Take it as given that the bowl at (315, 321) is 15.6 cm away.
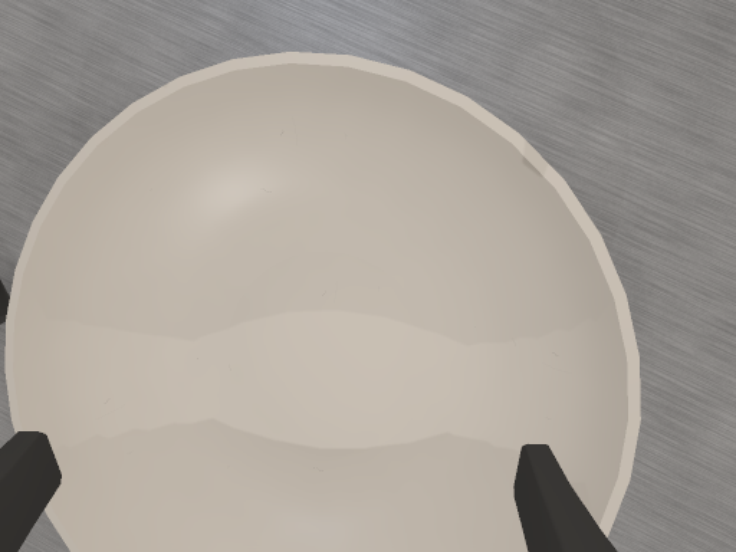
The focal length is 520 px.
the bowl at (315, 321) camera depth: 15.6 cm
